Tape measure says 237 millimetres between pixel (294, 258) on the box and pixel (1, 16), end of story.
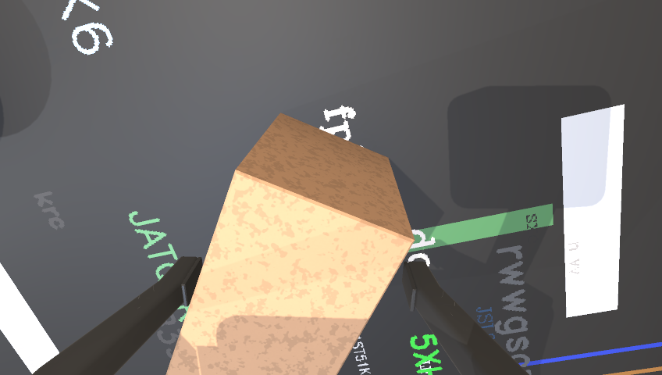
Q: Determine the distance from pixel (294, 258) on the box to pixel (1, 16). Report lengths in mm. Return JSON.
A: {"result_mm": 237}
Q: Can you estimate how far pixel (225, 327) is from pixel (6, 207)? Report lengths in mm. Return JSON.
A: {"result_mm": 222}
